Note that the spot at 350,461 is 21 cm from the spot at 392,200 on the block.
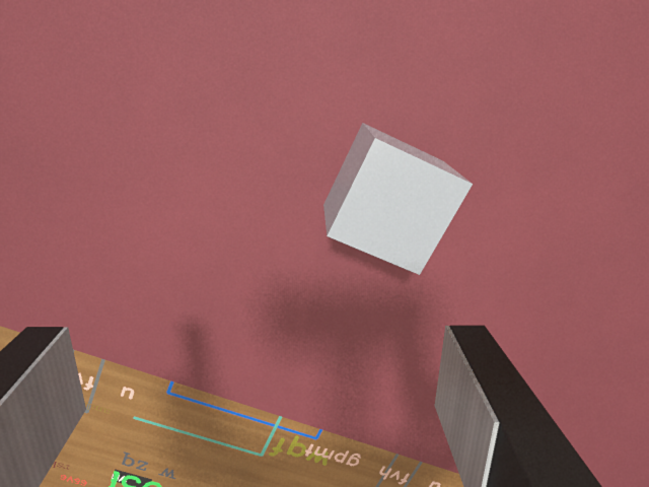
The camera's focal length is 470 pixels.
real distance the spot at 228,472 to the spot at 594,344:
25.8 cm
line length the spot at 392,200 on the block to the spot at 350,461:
21 cm
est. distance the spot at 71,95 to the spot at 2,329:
14.9 cm
